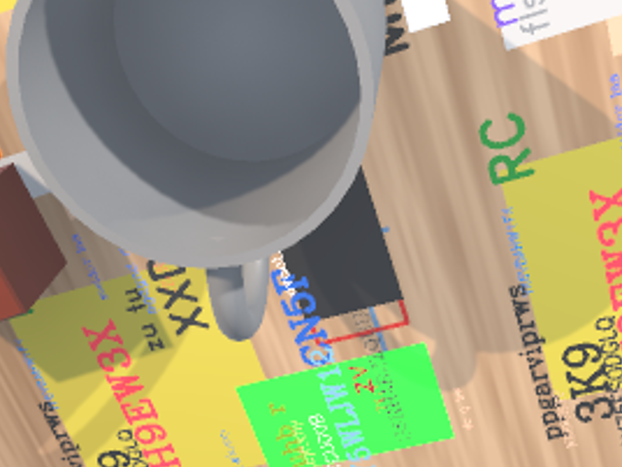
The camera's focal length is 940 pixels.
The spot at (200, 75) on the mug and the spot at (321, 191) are 79 millimetres apart.
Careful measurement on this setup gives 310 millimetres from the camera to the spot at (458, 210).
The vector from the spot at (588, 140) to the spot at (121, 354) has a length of 179 millimetres.
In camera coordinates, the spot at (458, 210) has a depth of 310 millimetres.
